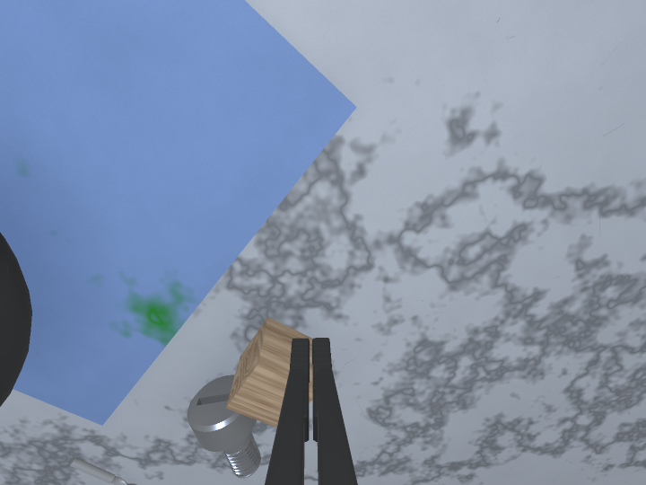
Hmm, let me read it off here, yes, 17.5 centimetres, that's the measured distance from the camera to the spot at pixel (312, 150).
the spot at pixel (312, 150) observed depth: 17.5 centimetres.
